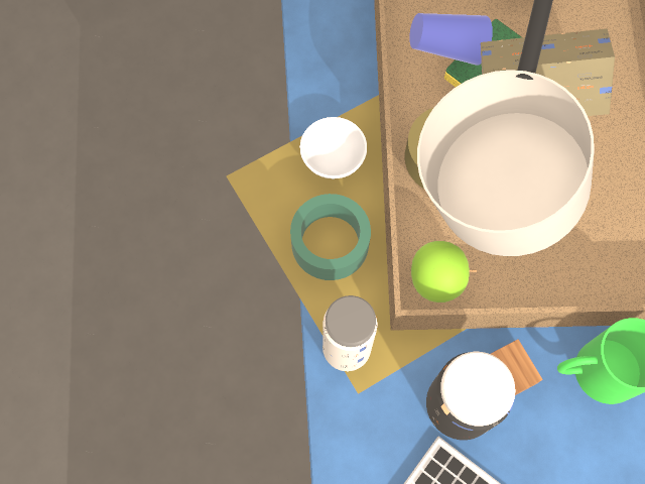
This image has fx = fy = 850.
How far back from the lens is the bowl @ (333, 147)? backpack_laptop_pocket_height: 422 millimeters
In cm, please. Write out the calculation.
Actual size: about 8.9 cm
Edges: (300, 147), (366, 147)
Size in pixels = 366 - 300 = 66 px
Depth = focal length * actual size / size in pixels = 850 * 8.9 / 66 = 114.6 cm
